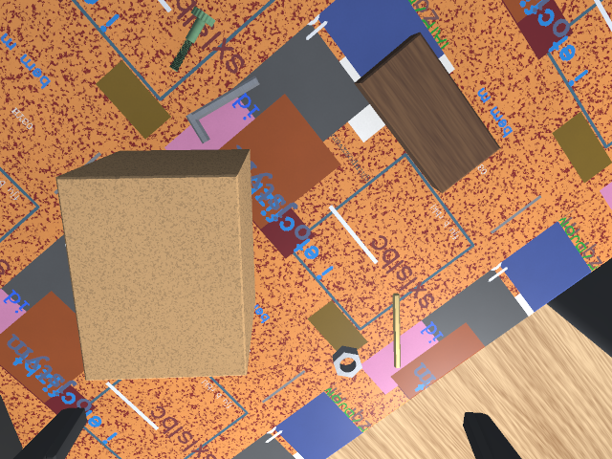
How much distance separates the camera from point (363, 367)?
About 31.8 centimeters from the camera.
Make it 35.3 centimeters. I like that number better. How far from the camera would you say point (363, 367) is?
I'd say 31.8 centimeters.
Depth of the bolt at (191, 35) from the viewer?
It's roughly 25.1 centimeters from the lens.
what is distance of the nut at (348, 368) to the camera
The camera is 31.3 centimeters from the nut at (348, 368).
